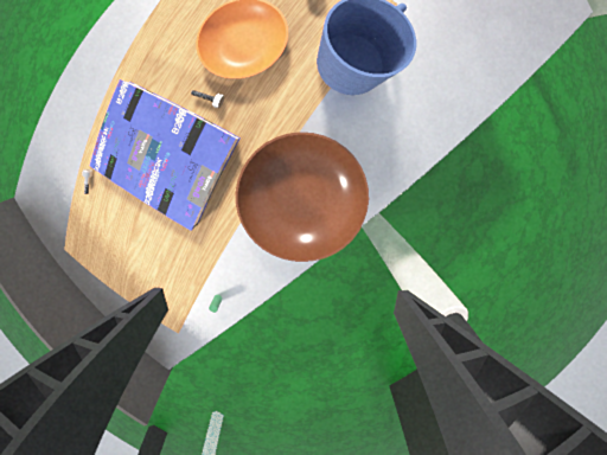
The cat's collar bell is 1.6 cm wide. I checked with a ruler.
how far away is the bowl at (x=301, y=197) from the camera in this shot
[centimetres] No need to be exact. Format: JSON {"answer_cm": 35}
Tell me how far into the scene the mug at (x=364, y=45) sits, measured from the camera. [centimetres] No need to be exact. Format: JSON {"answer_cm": 28}
